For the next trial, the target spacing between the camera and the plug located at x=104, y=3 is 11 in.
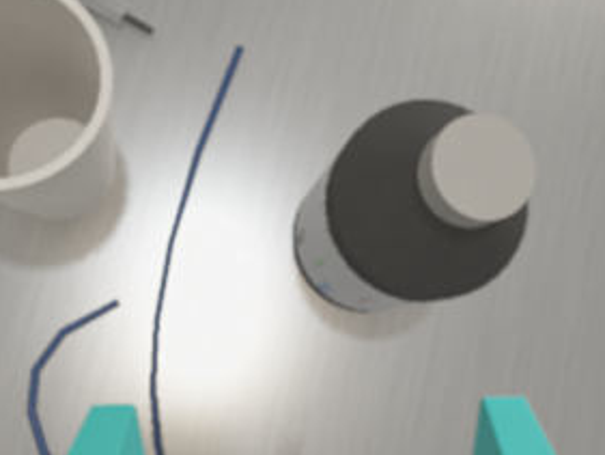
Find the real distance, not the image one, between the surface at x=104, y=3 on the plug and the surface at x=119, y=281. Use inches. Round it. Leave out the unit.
5
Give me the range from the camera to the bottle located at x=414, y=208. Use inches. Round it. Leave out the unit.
9
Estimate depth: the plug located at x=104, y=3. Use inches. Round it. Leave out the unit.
13
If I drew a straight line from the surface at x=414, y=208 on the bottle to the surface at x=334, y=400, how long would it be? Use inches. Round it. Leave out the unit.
6
